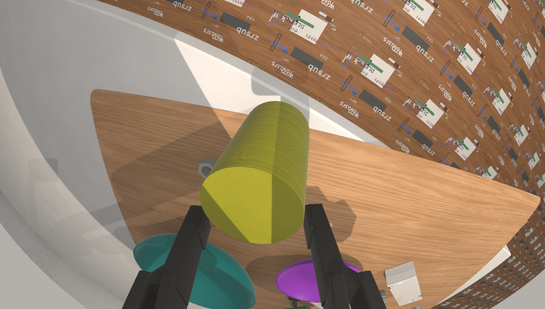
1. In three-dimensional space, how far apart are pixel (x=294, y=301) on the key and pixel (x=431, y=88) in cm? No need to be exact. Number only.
93
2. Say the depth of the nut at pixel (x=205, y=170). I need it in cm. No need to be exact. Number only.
19
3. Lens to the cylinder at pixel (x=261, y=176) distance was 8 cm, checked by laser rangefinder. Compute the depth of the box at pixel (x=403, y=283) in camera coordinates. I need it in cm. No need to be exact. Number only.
19
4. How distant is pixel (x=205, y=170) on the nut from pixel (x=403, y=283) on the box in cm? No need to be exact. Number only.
23
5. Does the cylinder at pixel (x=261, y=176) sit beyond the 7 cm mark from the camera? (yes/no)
Yes
